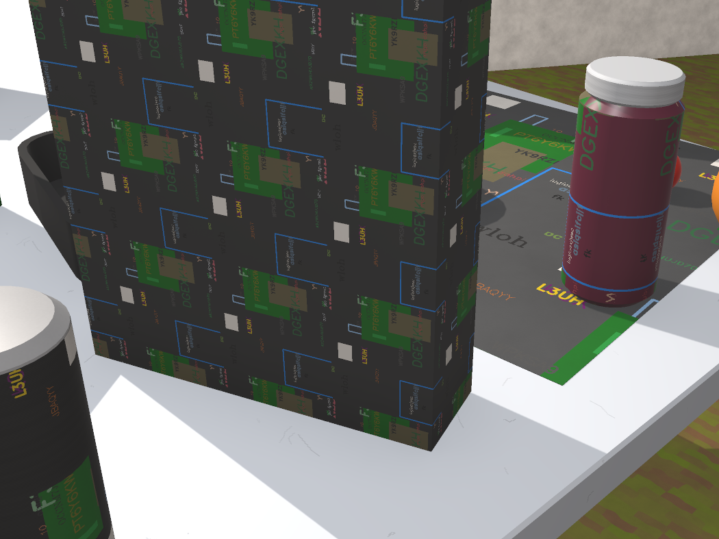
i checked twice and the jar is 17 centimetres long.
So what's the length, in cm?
17 centimeters

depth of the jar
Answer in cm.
58.1 centimeters

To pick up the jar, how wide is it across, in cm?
6.7 centimeters

